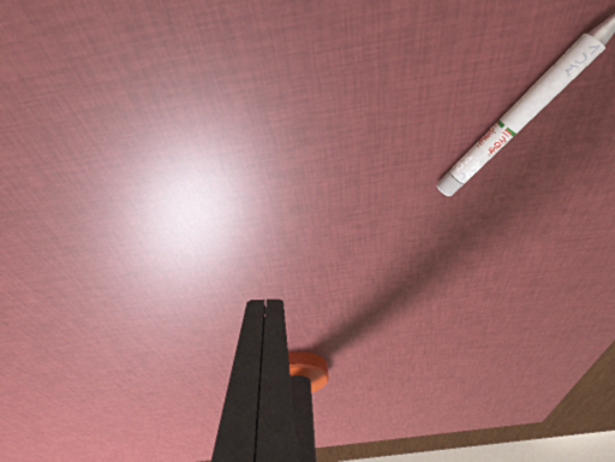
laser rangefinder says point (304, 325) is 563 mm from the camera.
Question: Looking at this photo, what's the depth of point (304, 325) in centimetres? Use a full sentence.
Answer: Point (304, 325) is at a depth of 56.3 cm.

